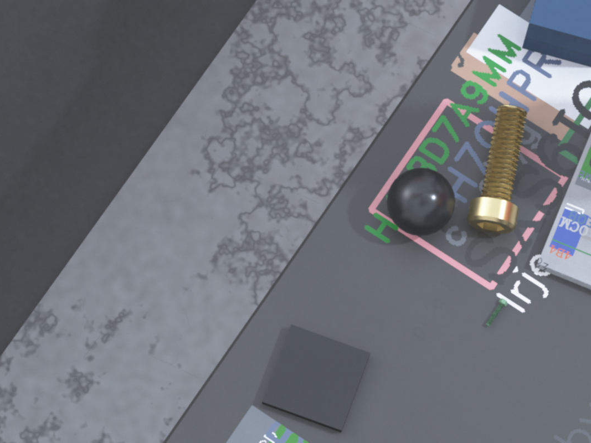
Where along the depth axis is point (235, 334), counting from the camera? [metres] That's 2.48 metres.
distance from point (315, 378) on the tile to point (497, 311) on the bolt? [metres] My estimate is 0.12 metres.
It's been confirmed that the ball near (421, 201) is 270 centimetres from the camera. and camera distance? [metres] You said it's 2.7 metres.
